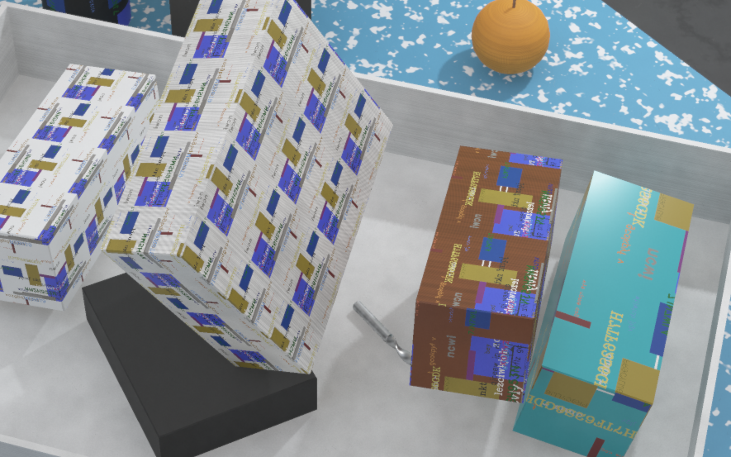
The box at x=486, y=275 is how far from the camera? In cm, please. 103.7 cm.
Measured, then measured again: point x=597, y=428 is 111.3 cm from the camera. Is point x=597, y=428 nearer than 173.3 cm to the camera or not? Yes.
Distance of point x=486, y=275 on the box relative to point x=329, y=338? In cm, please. 18.3 cm.
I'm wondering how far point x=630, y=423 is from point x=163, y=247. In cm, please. 33.9 cm.
